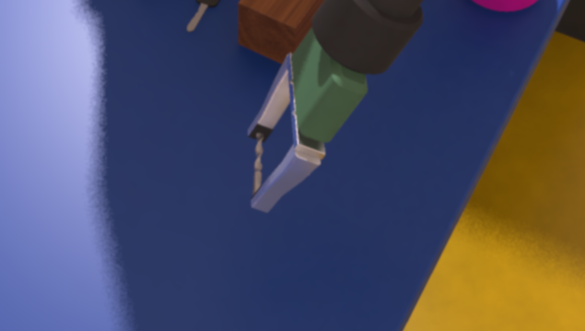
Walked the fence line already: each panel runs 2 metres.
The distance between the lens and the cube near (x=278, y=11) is 1.18 metres.
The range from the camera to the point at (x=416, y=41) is 1.23 metres.
